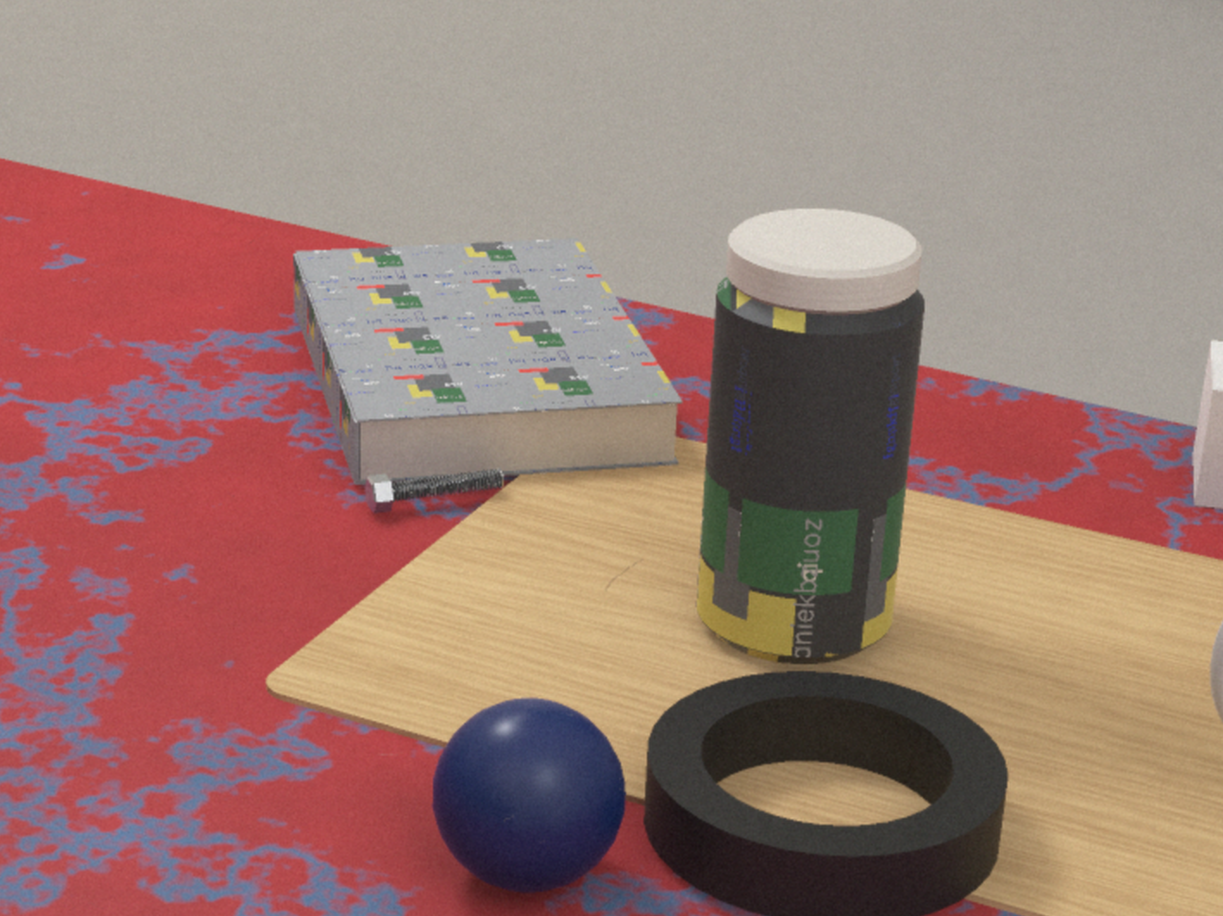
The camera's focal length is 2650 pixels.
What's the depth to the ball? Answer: 29.4 inches.
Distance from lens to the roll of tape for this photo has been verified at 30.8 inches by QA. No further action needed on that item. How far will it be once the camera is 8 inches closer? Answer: 22.8 inches.
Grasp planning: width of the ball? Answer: 2.2 inches.
